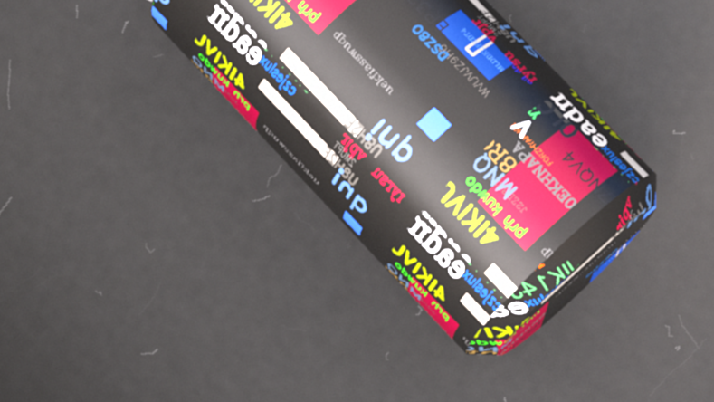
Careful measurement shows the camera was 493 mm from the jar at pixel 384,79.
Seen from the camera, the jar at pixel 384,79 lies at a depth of 493 mm.
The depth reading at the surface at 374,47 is 494 mm.
